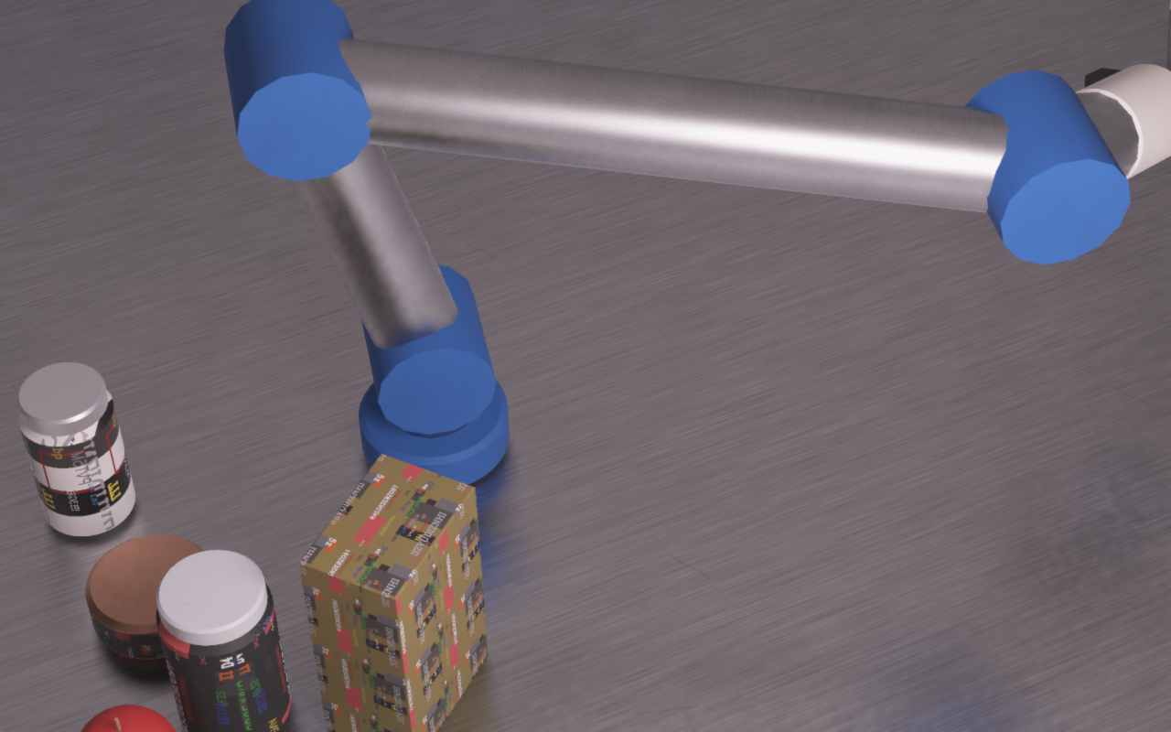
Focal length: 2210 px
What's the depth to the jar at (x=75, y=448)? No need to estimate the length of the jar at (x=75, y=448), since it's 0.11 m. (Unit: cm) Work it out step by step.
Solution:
Real span ~ 11.0 cm (from the question)
Opposite edges: (54, 364), (96, 533)
Span in the image = sqrt((96 - 54)**2 + (533 - 364)**2) = 174 px
Depth = focal length * real span / span in the image = 2210 * 11.0 / 174 = 139.7 cm
